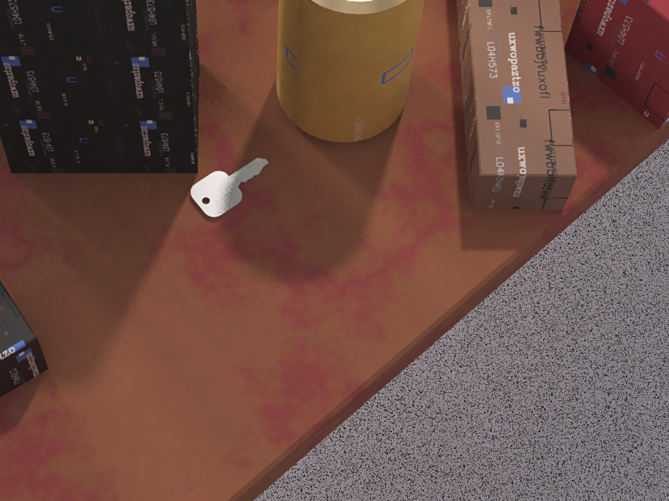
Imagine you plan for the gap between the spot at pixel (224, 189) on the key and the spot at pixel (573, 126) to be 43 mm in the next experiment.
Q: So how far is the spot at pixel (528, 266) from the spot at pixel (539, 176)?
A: 858 mm
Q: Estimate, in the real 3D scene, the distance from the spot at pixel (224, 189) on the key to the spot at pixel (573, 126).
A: 179 mm
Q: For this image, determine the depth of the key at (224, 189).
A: 737 mm
